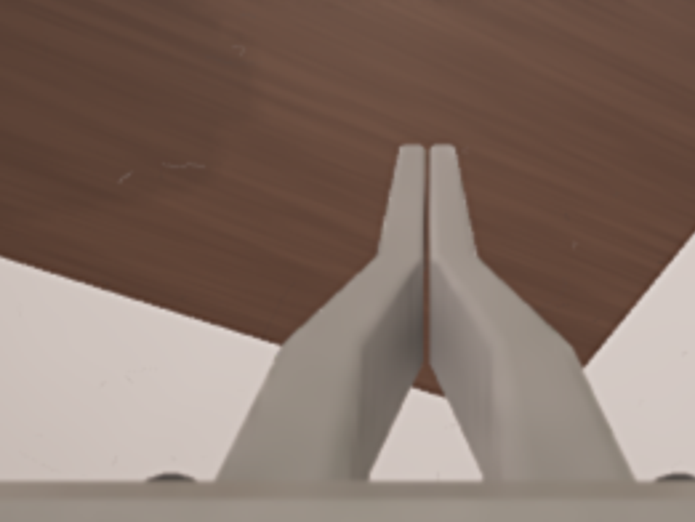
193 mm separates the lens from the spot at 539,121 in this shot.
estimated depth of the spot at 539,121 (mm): 193
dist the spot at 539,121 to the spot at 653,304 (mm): 87
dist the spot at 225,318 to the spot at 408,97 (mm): 109
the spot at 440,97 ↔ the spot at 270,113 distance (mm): 50
